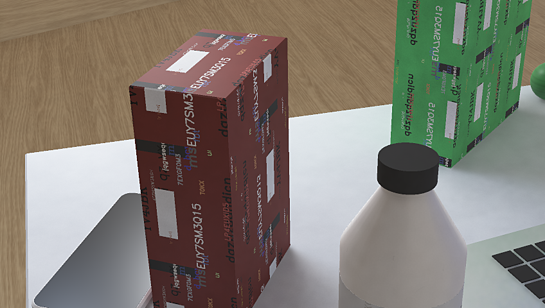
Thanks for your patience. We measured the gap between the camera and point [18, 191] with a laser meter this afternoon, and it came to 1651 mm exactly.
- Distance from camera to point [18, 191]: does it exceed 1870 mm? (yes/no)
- No.
